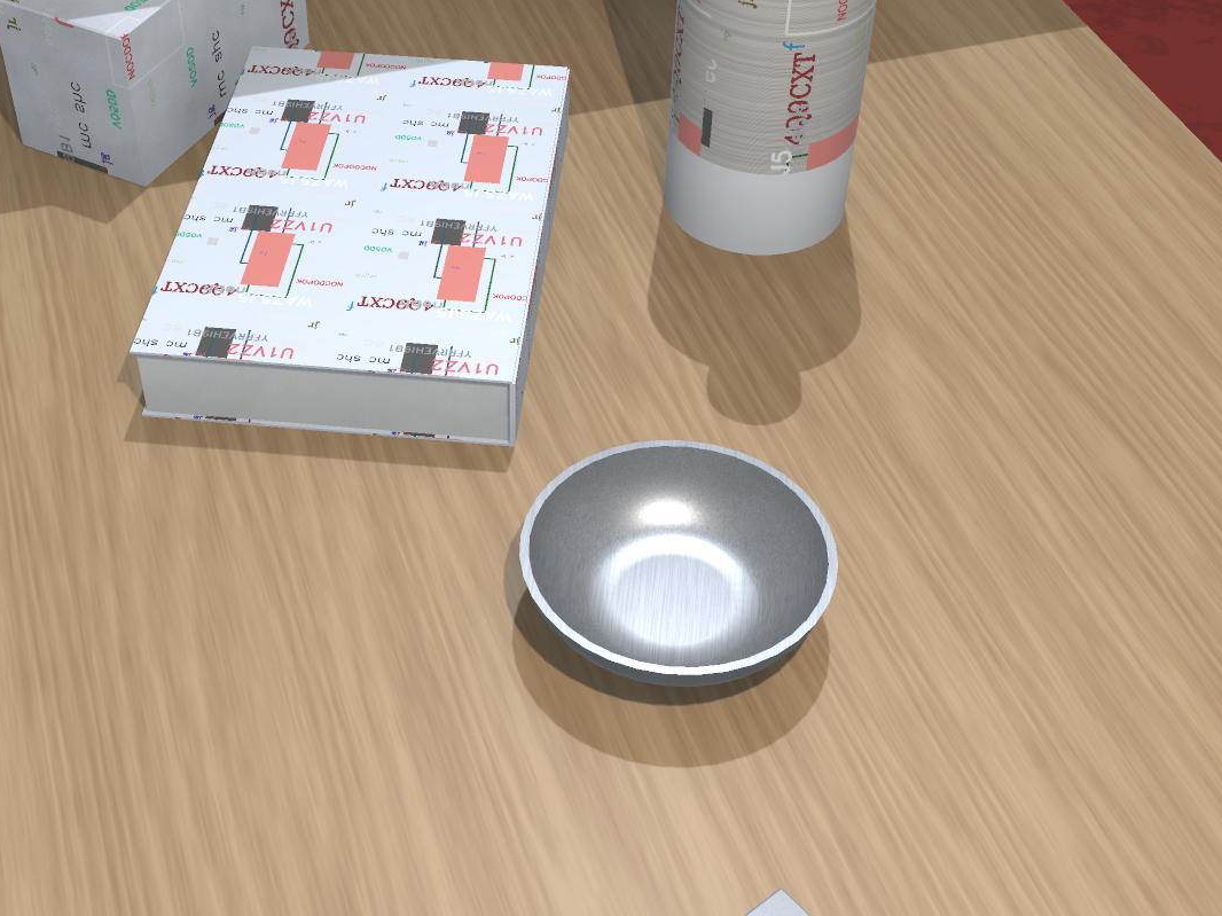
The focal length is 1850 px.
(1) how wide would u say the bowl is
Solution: ~4 in
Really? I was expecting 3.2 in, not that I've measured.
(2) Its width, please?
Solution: ~4 in
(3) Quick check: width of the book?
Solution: ~5.6 in
